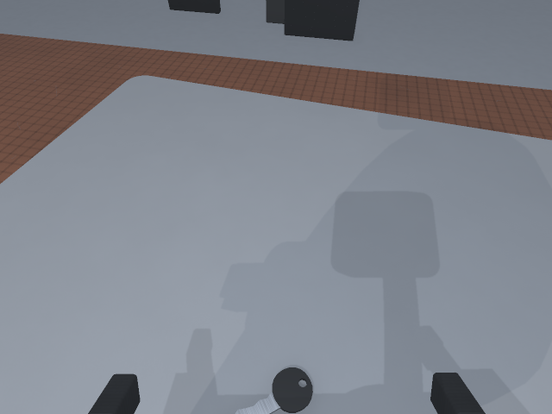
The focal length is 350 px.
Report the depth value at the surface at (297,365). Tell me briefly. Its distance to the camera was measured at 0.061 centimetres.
It looks closer to 17.5 centimetres, so I'd double-check that 0.061 centimetres.
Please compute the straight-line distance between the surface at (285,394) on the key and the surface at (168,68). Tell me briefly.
That's roughly 35.7 centimetres.
